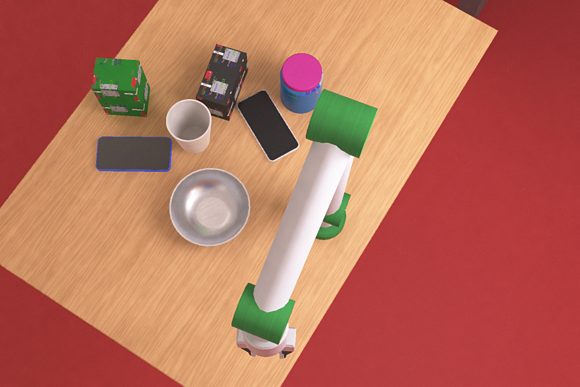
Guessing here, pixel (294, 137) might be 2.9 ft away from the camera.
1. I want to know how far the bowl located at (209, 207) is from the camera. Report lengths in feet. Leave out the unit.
5
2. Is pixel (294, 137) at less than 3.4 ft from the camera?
No
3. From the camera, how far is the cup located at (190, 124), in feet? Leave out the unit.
5.2
